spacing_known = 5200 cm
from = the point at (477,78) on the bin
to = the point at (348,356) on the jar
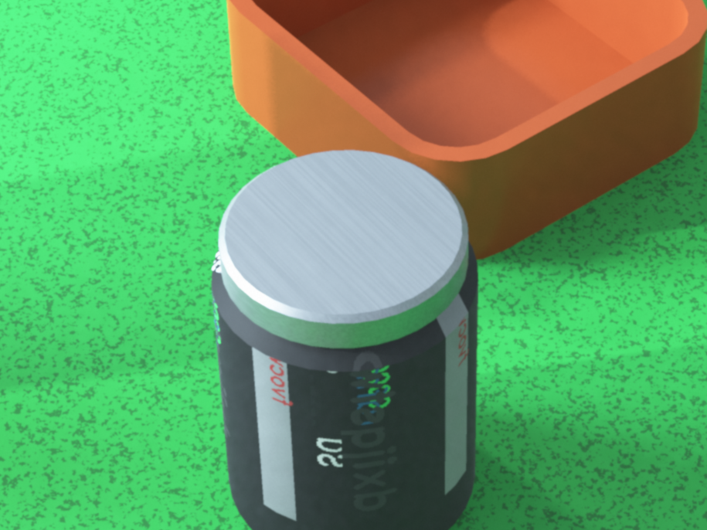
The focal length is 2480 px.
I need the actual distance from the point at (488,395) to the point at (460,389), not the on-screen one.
9.6 cm
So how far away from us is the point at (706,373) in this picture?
90.9 cm
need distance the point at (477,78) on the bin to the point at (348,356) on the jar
I think there's been a mix-up: it looks like 28 cm, not 5200 cm.
